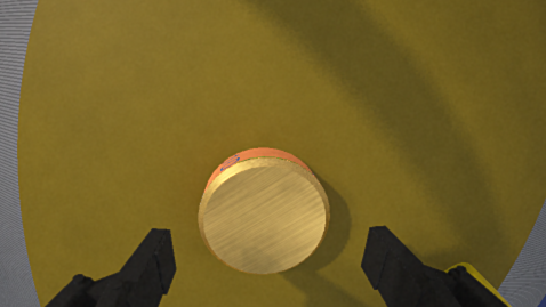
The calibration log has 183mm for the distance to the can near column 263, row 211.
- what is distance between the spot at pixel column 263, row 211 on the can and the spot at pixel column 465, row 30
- 264mm
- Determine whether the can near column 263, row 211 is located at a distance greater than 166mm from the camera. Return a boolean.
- True
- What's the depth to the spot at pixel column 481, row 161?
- 241mm
